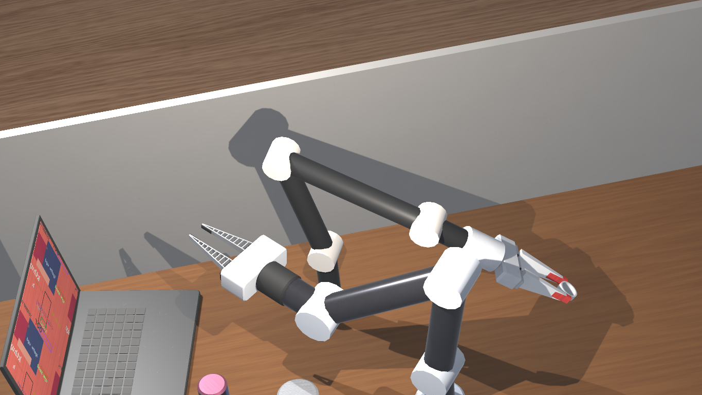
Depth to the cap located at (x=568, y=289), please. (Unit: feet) 10.1
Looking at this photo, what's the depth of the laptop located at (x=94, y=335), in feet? 10.8
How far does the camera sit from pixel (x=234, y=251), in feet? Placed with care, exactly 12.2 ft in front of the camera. 12.2
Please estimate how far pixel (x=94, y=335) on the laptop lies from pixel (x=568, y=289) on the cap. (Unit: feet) 3
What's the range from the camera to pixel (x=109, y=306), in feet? 11.3
